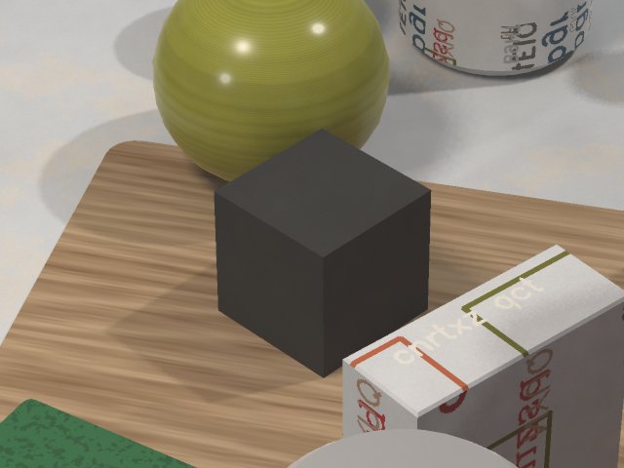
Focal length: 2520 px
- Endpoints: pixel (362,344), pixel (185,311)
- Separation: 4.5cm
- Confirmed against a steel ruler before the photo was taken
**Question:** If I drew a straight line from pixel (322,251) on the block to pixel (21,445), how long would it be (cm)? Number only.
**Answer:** 8.1

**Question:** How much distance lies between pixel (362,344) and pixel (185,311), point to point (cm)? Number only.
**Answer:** 4.5

